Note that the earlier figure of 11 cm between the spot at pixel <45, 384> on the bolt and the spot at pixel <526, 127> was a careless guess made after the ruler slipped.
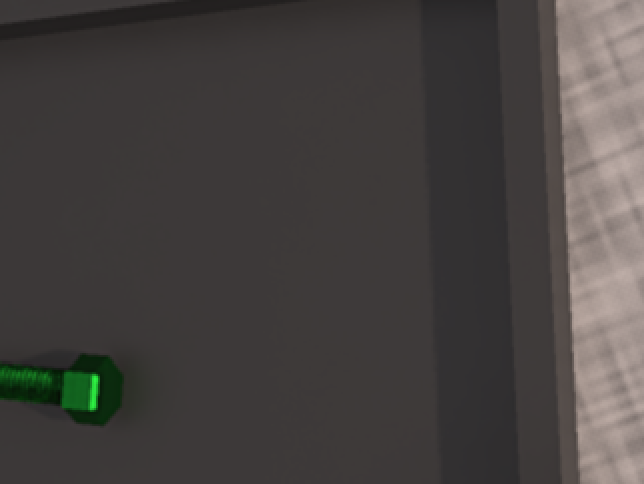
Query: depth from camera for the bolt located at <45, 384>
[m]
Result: 0.225
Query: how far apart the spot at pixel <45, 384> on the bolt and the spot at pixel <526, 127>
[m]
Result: 0.084
